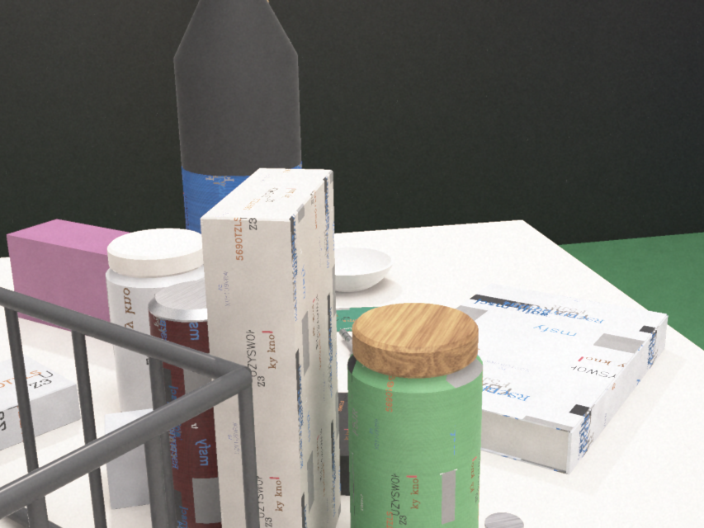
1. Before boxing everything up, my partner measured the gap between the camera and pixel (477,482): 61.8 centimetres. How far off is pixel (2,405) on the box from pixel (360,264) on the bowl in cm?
About 55.7 centimetres.
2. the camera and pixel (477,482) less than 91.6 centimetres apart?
Yes.
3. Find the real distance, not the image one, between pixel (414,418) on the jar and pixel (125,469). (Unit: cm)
About 27.9 centimetres.
